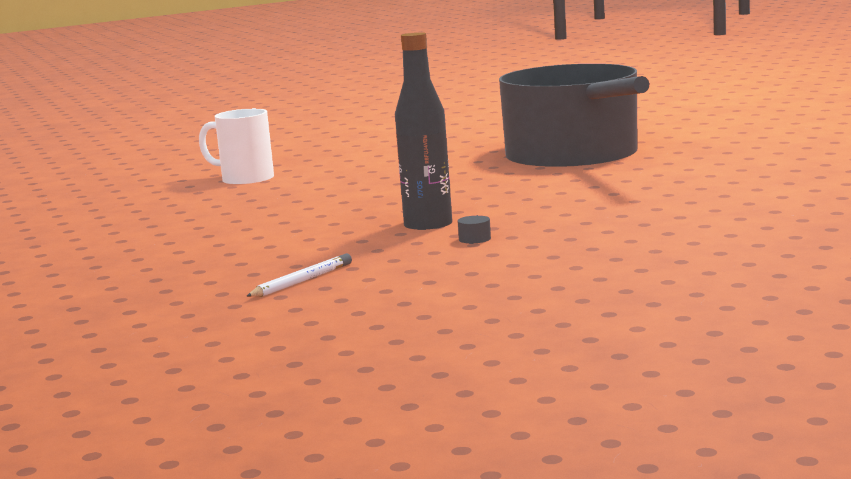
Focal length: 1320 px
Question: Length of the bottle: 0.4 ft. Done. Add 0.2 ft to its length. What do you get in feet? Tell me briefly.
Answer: That would be 0.6 ft.

